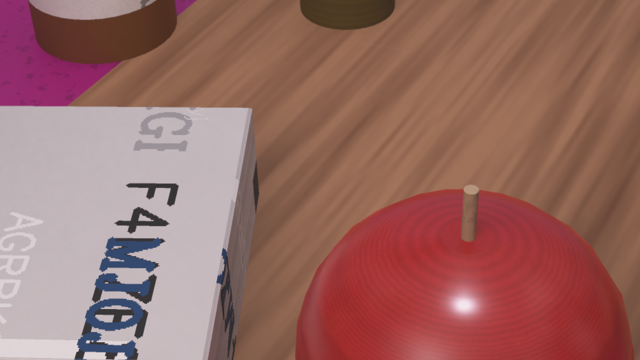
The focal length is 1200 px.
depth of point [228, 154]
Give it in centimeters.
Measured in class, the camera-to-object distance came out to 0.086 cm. 0.086 cm can't be right. It looks like about 27 cm.
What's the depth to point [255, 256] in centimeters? 28 cm.
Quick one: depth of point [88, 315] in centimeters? 23 cm.
